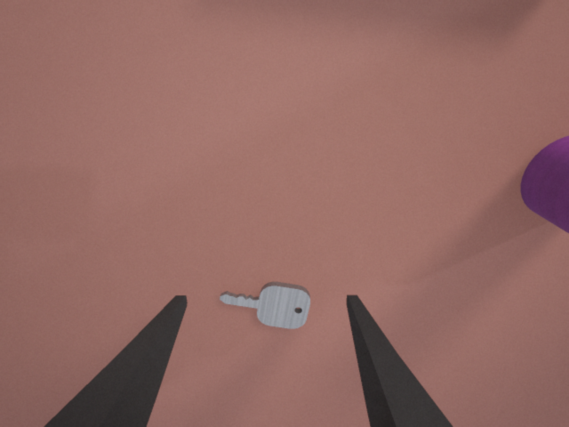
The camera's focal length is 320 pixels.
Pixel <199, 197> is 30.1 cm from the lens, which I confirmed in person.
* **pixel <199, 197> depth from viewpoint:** 30.1 cm
